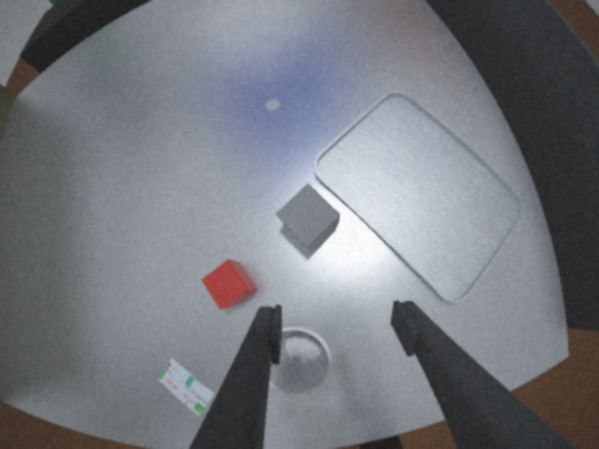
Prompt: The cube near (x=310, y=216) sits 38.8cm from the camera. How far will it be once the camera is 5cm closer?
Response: 33.8cm

